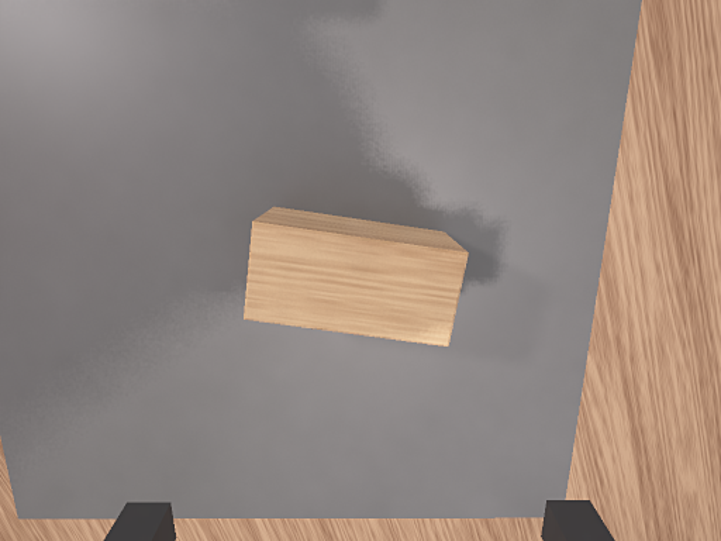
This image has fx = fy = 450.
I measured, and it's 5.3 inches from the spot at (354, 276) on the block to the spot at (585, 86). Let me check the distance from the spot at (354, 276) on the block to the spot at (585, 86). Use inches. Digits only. 5.3
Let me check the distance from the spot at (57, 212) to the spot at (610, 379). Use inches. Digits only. 11.2
